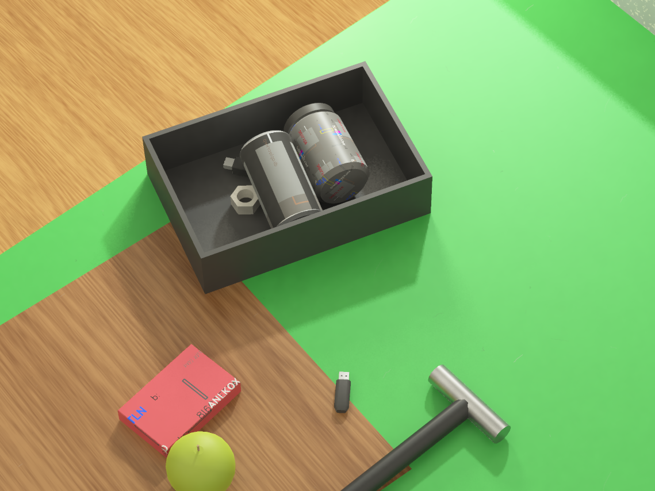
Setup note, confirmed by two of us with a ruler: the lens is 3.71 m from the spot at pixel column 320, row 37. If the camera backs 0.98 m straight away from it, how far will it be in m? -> 4.69
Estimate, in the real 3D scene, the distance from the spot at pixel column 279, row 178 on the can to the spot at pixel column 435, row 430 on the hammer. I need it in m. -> 0.37
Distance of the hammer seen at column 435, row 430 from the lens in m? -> 2.32
